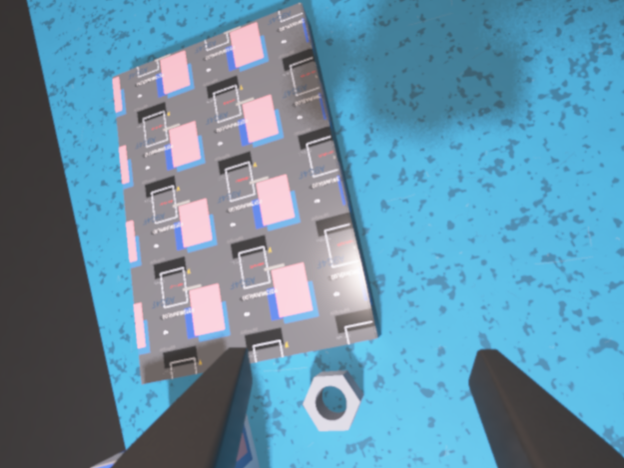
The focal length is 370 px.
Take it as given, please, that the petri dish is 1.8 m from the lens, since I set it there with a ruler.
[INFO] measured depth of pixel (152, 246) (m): 0.282
